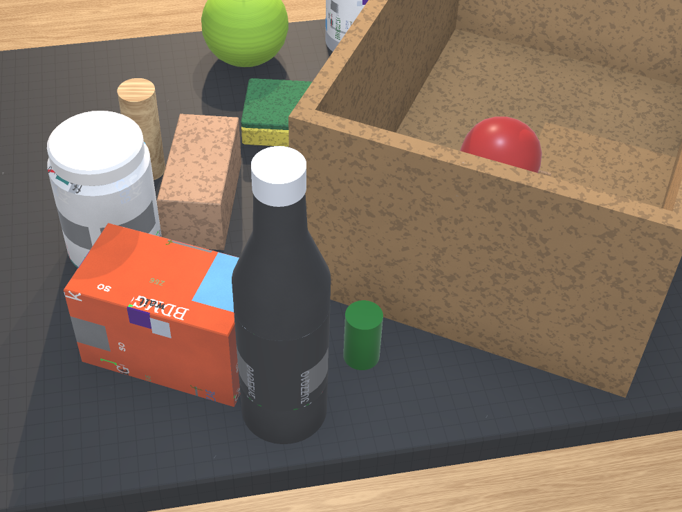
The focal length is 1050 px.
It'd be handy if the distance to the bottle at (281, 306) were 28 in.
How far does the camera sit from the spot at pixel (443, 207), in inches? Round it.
27 in
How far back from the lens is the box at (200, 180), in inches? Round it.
32 in
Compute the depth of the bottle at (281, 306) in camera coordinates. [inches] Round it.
24 in
